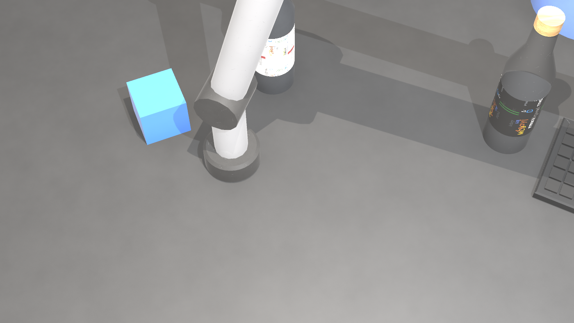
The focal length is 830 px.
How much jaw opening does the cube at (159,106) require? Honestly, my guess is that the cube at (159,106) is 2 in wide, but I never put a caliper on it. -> roughly 2.5 in
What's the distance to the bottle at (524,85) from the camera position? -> roughly 38.1 in
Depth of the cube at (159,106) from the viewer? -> roughly 41.4 in
